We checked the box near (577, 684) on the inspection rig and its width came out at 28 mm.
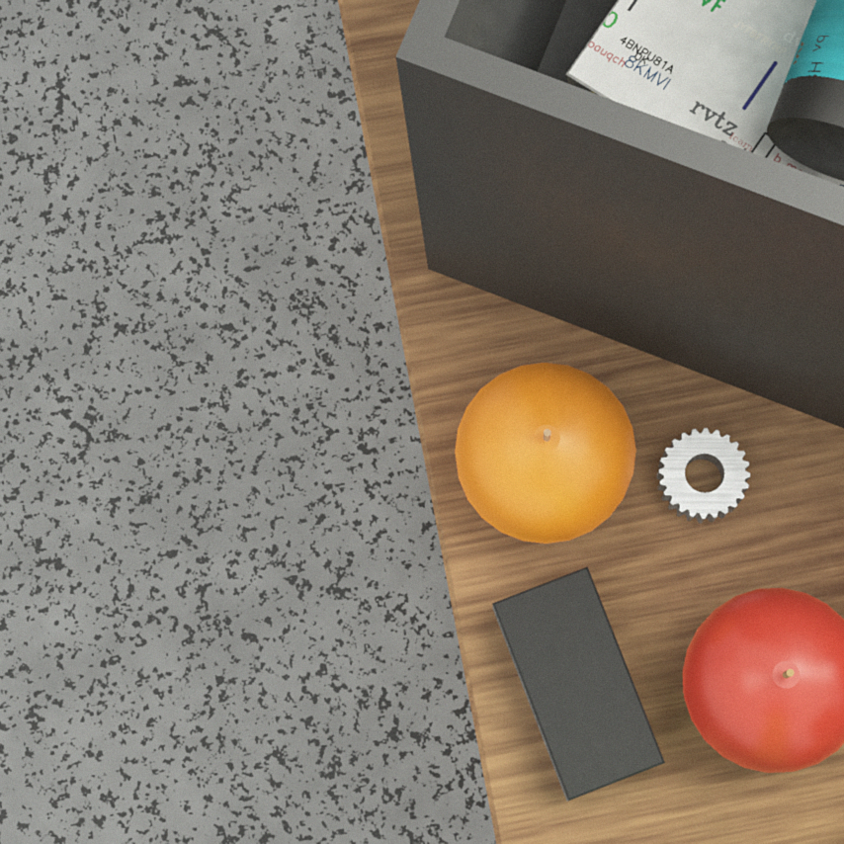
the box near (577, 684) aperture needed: 28 mm
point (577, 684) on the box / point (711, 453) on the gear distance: 75 mm
